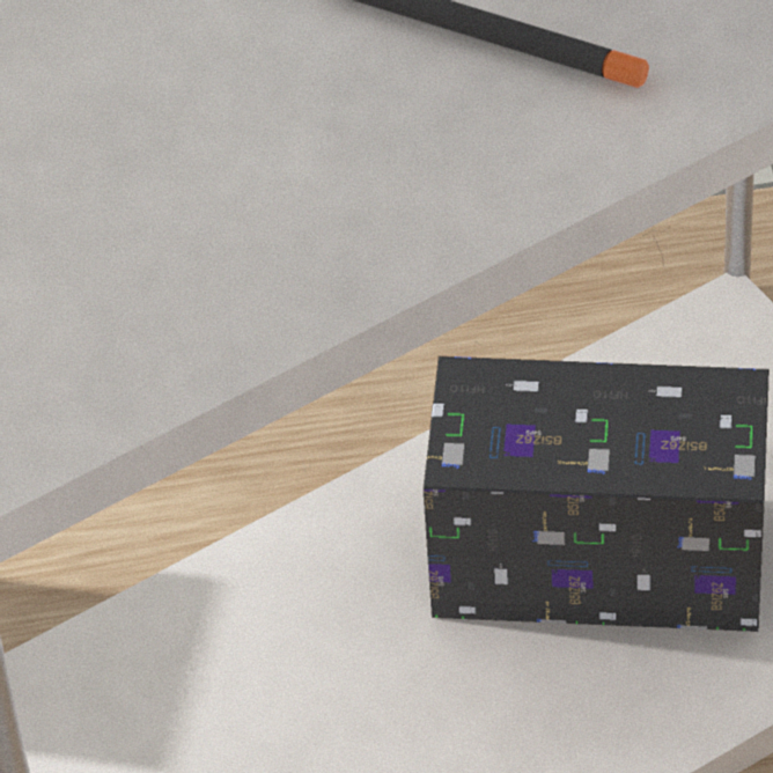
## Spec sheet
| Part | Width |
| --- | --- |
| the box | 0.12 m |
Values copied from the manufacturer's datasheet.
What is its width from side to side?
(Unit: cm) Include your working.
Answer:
Real size ≈ 12.0 cm (as stated)
There's nothing to calculate: the width is 12.0 cm.
